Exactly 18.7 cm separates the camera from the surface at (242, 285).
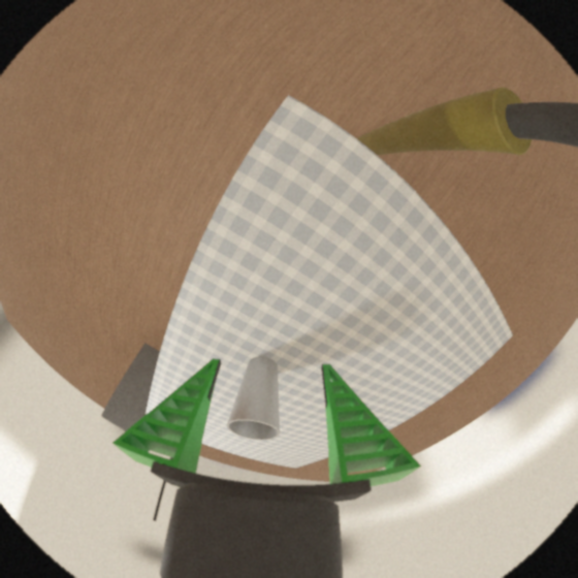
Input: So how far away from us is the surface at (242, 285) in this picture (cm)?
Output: 18.7 cm from the camera.
